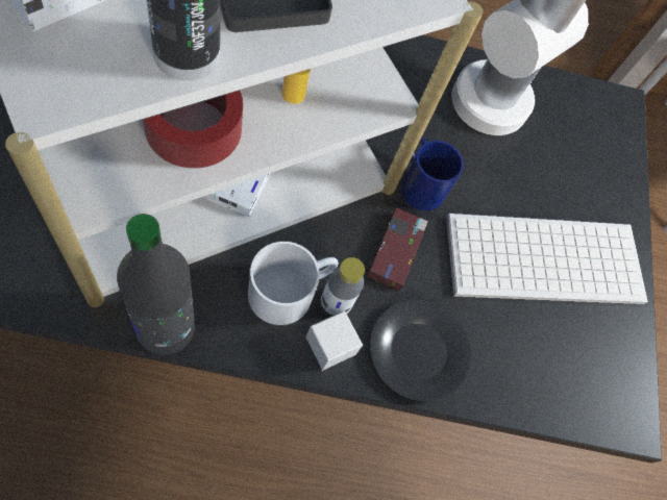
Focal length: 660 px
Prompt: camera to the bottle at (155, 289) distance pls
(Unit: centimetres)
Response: 67.6 cm

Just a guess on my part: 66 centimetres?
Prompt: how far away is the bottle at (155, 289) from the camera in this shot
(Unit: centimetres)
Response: 67.6 cm

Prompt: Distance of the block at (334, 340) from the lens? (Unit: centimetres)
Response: 85.3 cm

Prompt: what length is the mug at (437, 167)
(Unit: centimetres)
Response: 10.9 cm

